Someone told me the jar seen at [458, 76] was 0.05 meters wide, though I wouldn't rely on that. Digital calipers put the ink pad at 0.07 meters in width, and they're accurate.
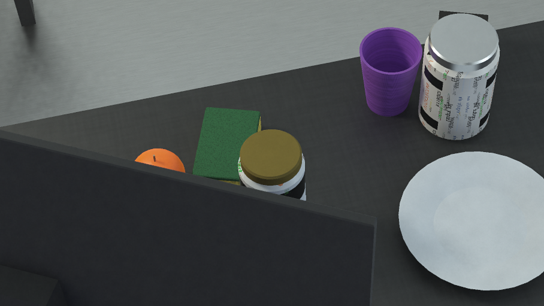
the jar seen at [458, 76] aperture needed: 0.08 meters.
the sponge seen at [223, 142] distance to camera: 1.34 meters.
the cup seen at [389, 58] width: 0.06 meters.
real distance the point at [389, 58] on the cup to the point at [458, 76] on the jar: 0.13 meters.
